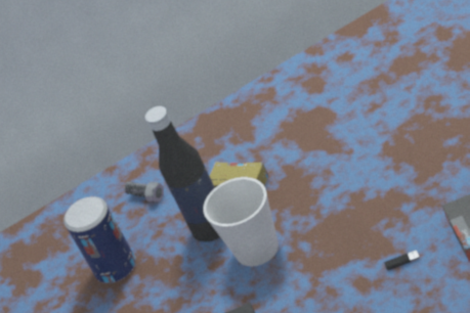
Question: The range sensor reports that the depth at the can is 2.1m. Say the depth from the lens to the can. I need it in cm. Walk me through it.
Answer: Depth ≈ 210.0 cm, as given
So the depth is 210.0 cm.
